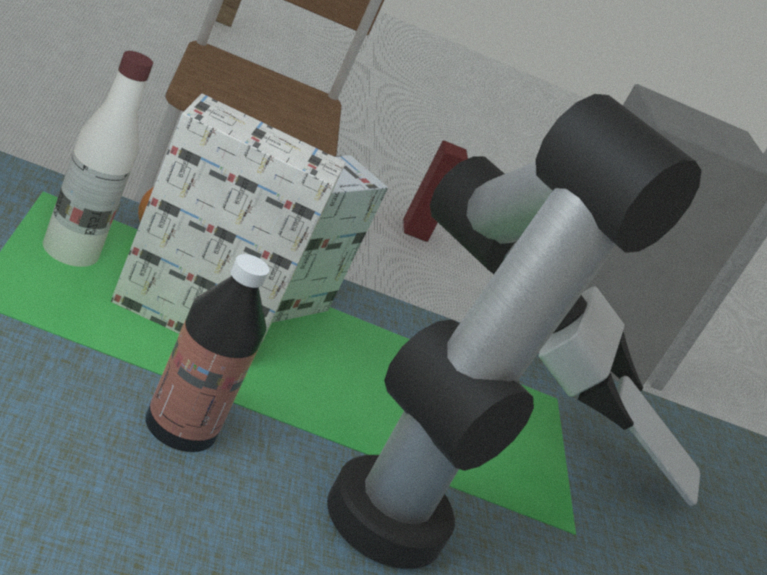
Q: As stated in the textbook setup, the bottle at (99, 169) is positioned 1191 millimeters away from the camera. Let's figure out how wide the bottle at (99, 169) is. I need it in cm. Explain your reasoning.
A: Distance from the camera ≈ 119.1 cm, as given
Opposite edges: (74, 148), (131, 167)
Span in the image = √((131 − 74)² + (167 − 148)²) = 60 px
Focal length ≈ 1190 px
True span = distance from the camera × span in the image / focal length = 119.1 × 60 / 1190 = 6.0 cm
